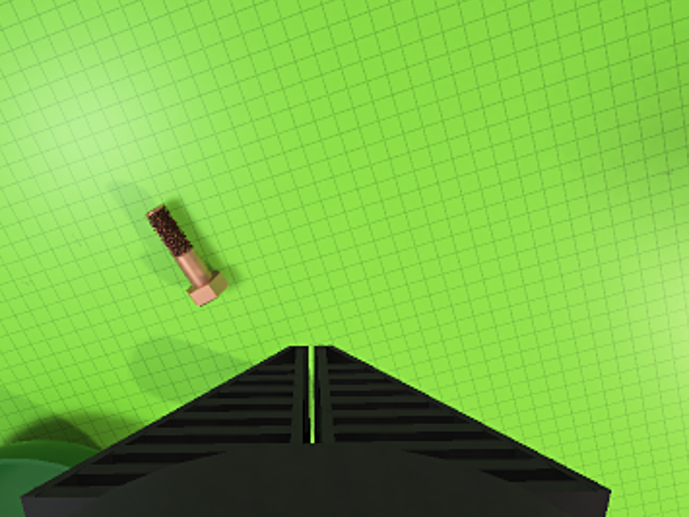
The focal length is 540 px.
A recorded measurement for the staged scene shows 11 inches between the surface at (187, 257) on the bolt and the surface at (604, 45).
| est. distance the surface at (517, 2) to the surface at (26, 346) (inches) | 16 |
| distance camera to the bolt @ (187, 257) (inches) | 13 |
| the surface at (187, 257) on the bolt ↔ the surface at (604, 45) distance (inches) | 11 |
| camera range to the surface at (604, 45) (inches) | 13 |
